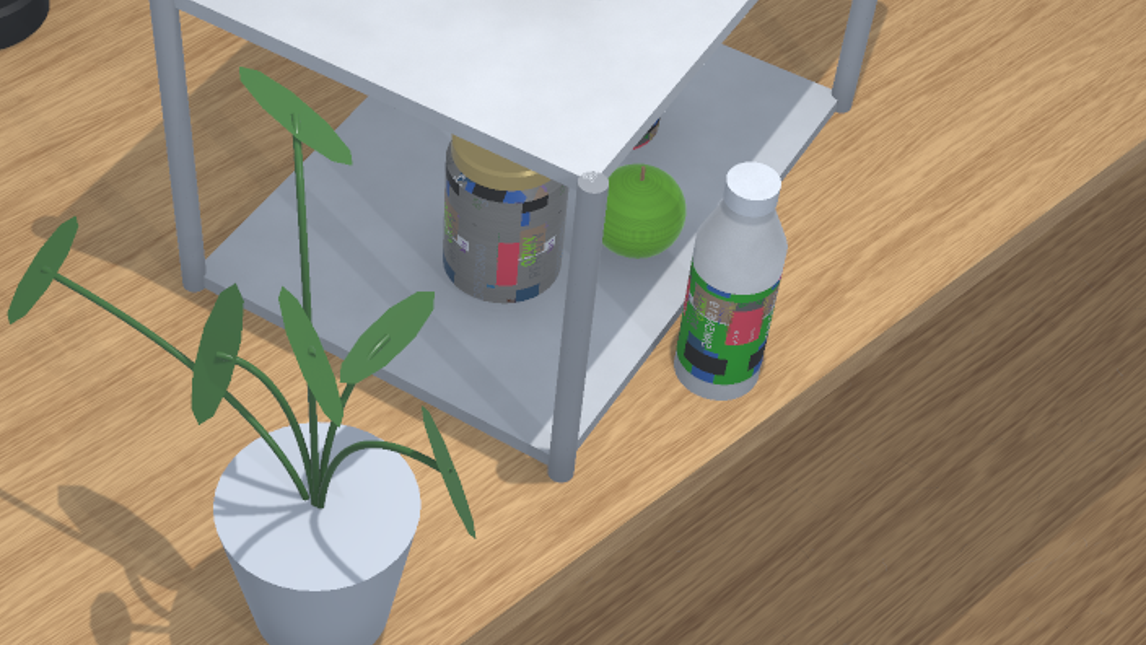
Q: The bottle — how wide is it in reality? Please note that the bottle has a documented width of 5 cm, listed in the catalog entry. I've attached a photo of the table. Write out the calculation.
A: Real span = 5.0 cm (as stated)
No estimate is needed, so the answer is 5.0 cm.
